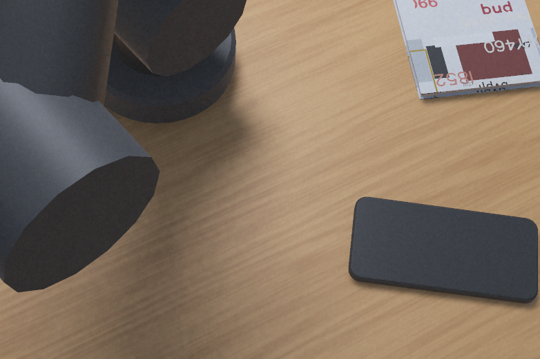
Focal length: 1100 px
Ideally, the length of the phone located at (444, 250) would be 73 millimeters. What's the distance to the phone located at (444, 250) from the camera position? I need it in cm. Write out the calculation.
Physical size ≈ 14.9 cm
Endpoints: (351, 237), (537, 262)
Size in pixels = sqrt((537 - 351)^2 + (262 - 237)^2) = 188 px
Distance = focal length * physical size / size in pixels = 1100 * 14.9 / 188 = 87.2 cm
